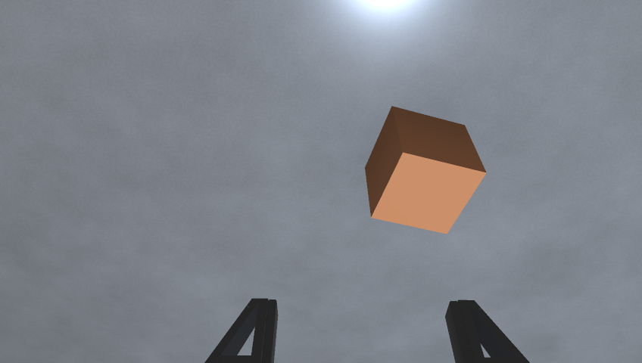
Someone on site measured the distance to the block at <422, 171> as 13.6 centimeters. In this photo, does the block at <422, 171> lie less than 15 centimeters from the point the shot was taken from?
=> Yep
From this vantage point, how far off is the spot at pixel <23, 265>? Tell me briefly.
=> 20.2 centimeters from the camera.
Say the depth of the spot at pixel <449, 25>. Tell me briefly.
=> Depth: 13.6 centimeters.
